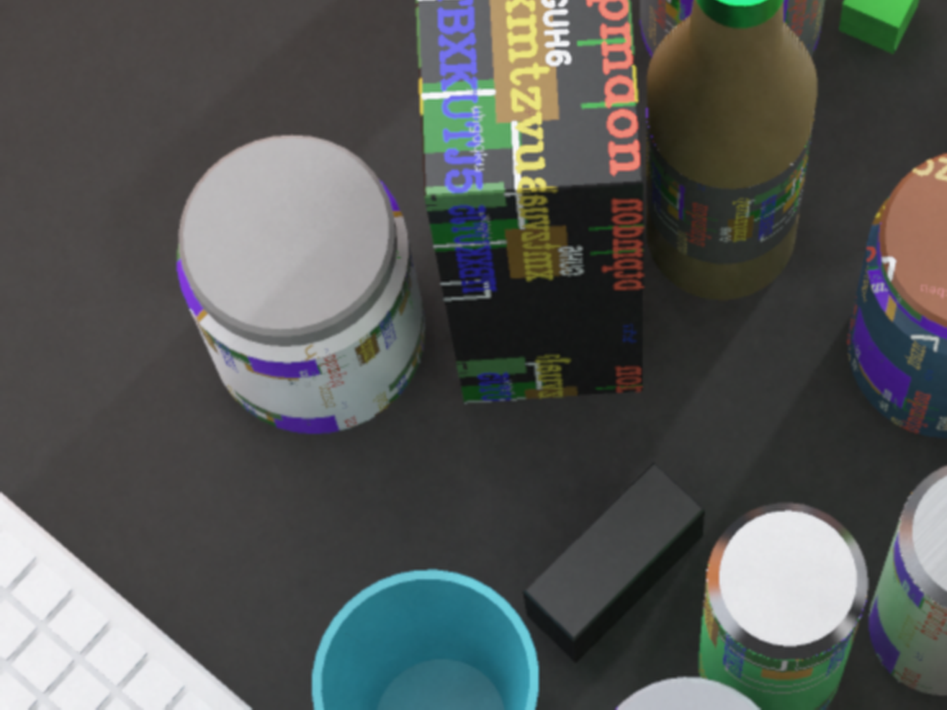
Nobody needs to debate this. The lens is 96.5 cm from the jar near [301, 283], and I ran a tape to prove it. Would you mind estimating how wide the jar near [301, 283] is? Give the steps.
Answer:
Depth = 96.5 cm (your figure)
Opposite edges: (192, 311), (411, 257)
Size in pixels = √((411 - 192)² + (311 - 257)²) = 226 px
Focal length ≈ 2690 px
Real size = depth × size in pixels / focal length = 96.5 × 226 / 2690 = 8.1 cm
